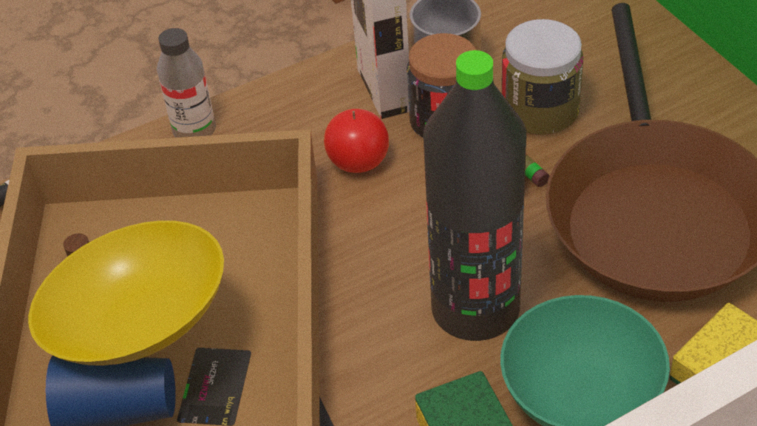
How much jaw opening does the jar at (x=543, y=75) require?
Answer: approx. 0.09 meters
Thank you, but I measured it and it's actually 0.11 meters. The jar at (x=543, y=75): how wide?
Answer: 0.11 meters
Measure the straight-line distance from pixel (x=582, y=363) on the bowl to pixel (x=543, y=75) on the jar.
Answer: approx. 0.42 meters
